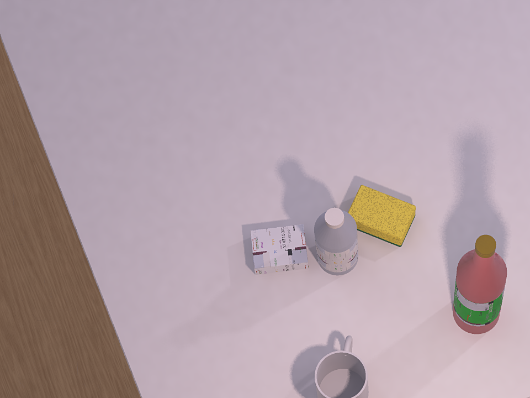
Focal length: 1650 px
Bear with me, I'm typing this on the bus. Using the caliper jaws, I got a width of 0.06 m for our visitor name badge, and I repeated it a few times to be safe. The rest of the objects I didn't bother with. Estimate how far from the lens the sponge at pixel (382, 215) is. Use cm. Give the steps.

Actual span ≈ 7.2 cm
Edges: (372, 236), (389, 195)
Span in the image = √((389 − 372)² + (236 − 195)²) = 44 px
Depth = focal length × actual span ÷ span in the image = 1650 × 7.2 ÷ 44 = 270.0 cm
